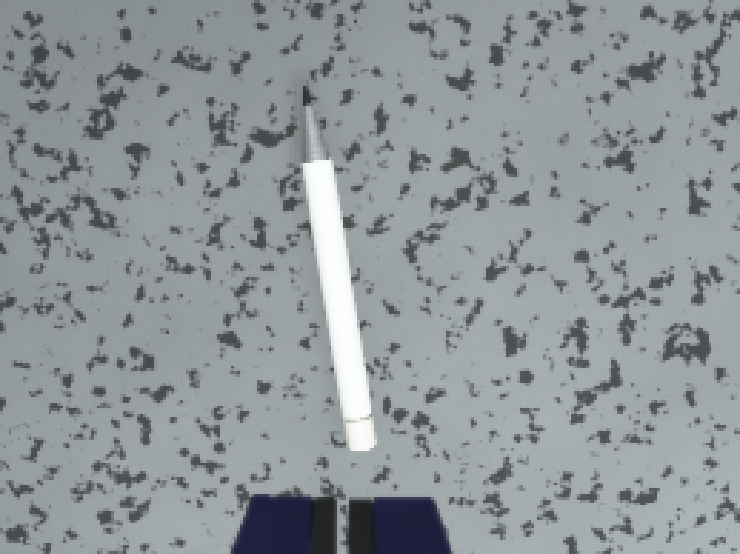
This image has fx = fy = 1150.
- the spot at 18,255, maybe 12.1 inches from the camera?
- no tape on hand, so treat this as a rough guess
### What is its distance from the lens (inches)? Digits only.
11.1

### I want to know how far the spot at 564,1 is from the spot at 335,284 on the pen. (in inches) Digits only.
3.3

